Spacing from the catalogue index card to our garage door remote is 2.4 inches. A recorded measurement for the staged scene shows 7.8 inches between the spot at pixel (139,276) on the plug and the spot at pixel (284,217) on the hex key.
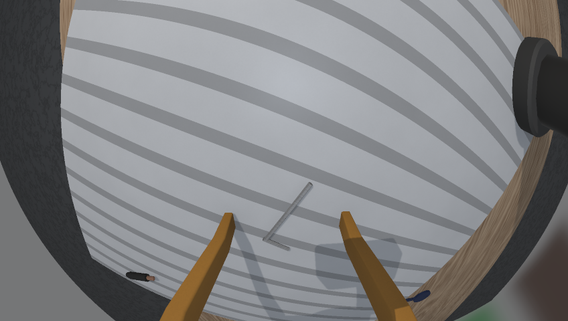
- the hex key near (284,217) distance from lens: 5.6 inches.
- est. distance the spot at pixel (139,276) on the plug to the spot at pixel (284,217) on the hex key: 7.8 inches.
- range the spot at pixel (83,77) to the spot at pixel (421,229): 11.6 inches.
